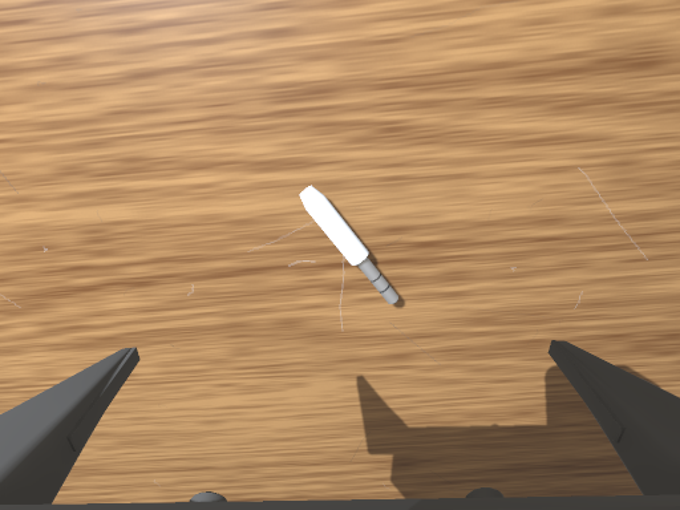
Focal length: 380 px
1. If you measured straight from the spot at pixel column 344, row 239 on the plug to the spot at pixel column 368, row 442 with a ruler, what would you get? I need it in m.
0.143
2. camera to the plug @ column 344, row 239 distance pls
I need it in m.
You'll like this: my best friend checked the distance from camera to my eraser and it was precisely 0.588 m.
0.174
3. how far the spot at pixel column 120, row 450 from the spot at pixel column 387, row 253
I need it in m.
0.218
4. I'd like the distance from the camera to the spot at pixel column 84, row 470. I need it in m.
0.252
